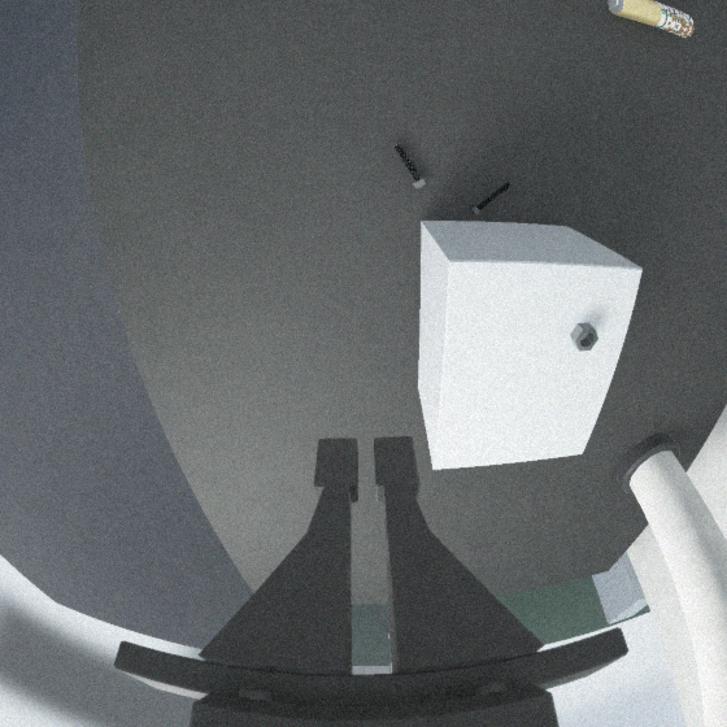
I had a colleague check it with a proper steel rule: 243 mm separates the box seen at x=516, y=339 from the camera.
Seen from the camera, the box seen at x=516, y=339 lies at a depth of 243 mm.
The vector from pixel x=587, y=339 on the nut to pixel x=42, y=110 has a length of 1828 mm.
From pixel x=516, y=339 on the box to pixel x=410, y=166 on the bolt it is 169 mm.
